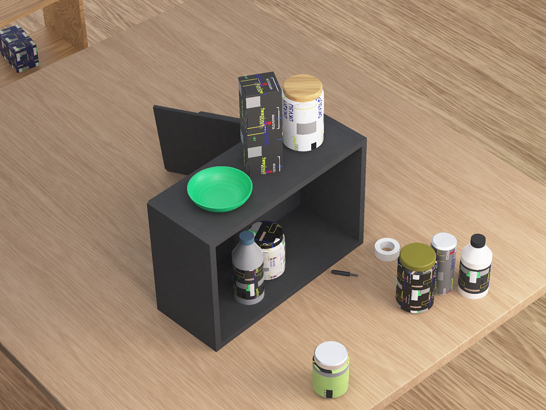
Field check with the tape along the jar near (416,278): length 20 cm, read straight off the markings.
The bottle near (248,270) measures 9 cm across.
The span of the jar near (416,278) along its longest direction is 20 cm.
